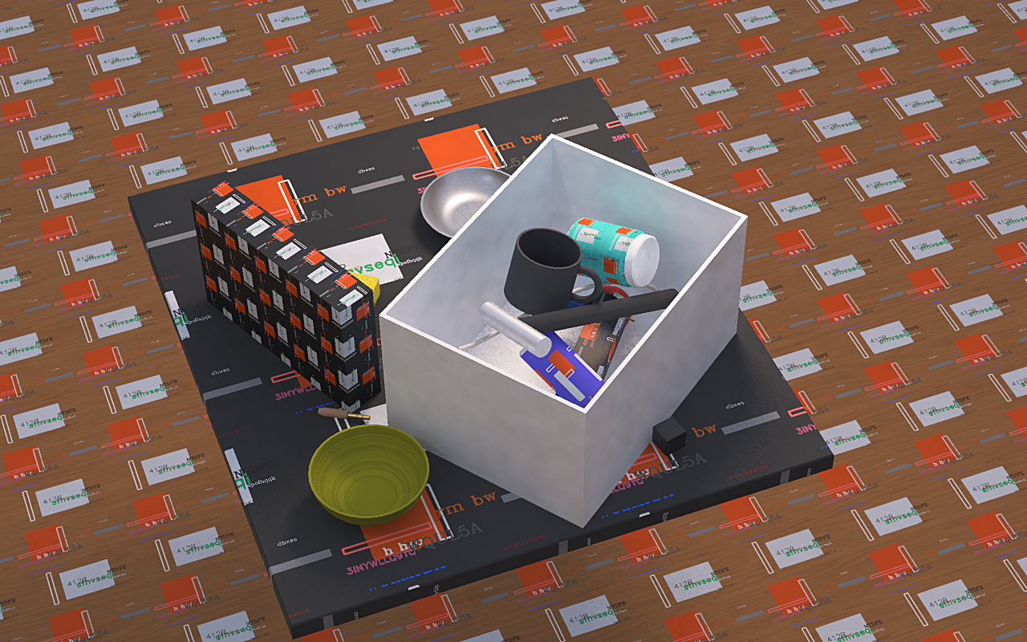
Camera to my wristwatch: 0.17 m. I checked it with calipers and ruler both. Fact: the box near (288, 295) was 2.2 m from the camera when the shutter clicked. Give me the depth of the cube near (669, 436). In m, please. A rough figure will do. 2.2
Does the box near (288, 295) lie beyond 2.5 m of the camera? no
